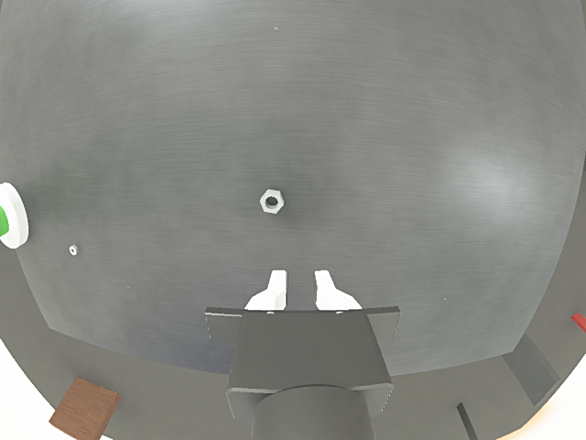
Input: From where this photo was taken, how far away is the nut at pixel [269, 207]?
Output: Its depth is about 21.1 centimetres.
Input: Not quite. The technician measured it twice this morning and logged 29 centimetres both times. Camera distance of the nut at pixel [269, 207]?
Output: 29 centimetres.
